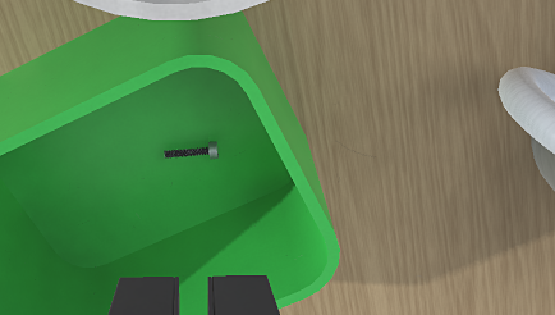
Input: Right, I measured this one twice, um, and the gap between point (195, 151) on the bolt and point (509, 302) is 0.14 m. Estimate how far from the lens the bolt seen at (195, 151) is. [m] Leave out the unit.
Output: 0.248
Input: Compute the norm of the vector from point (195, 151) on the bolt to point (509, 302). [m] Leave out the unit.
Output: 0.14
